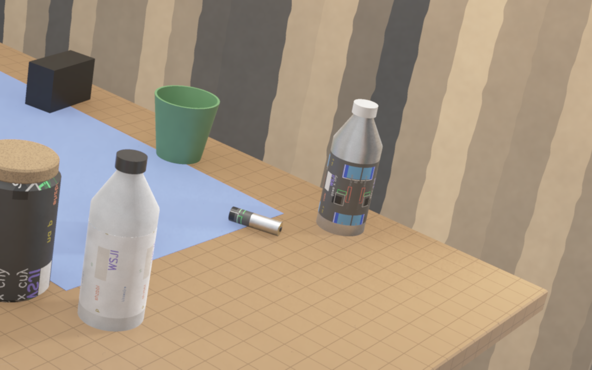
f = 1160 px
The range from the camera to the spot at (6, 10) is 2.236m.
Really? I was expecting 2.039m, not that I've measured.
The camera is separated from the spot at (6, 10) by 2.236m.
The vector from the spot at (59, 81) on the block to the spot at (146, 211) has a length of 0.591m.
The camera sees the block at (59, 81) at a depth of 1.638m.
